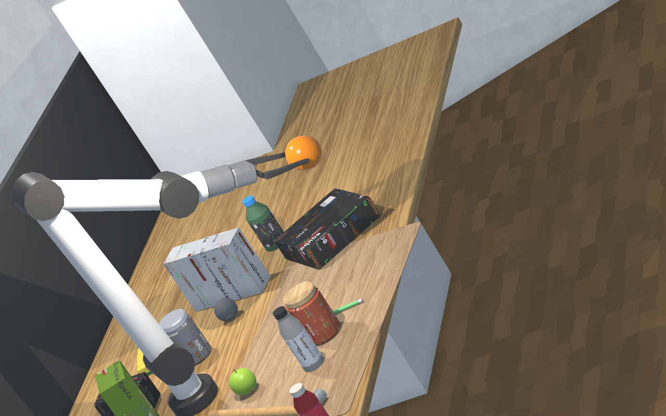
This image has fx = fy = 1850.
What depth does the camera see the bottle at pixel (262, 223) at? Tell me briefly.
The camera sees the bottle at pixel (262, 223) at a depth of 4.57 m.
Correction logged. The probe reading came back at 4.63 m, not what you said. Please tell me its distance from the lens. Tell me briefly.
The bottle at pixel (262, 223) has a depth from the camera of 4.63 m.
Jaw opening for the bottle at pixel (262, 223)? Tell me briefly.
The span of the bottle at pixel (262, 223) from edge to edge is 0.06 m.
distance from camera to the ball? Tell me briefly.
The distance between the lens and the ball is 4.44 m.
